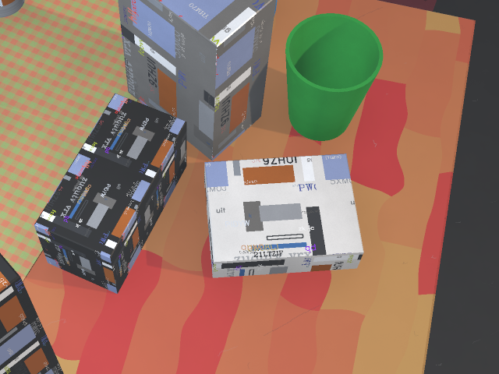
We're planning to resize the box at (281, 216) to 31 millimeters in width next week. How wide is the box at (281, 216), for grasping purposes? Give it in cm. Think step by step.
Distance ≈ 67.9 cm
Edge pixels: (207, 220), (356, 210)
Span in the image = √((356 - 207)² + (220 - 210)²) = 149 px
Focal length ≈ 880 px
True span = distance · span in the image / focal length = 67.9 · 149 / 880 = 11.5 cm
